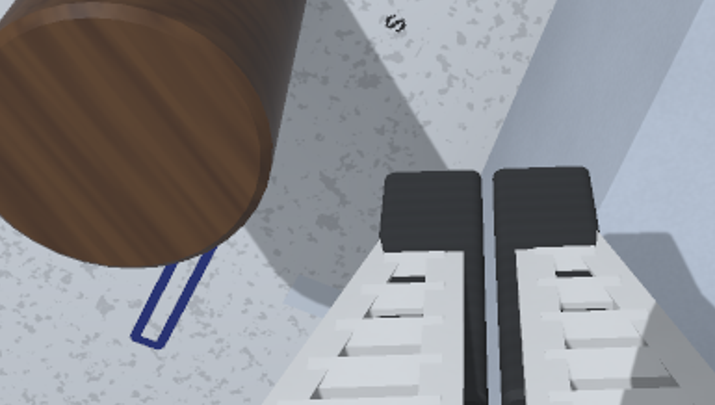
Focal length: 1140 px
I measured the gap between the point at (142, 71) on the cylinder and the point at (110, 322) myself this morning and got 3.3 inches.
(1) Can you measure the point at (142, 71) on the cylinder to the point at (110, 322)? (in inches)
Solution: 3.3
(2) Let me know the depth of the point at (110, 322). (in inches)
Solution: 7.2
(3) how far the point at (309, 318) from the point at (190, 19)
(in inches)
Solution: 3.3
